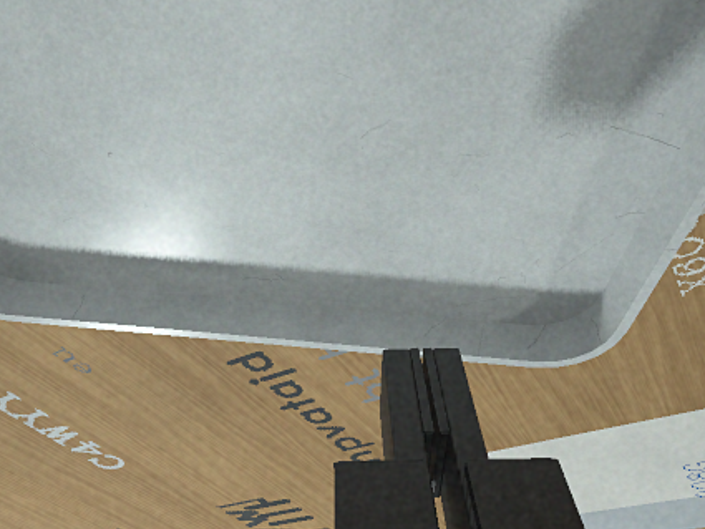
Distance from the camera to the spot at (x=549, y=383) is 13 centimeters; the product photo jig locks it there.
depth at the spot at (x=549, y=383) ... 13 centimeters.
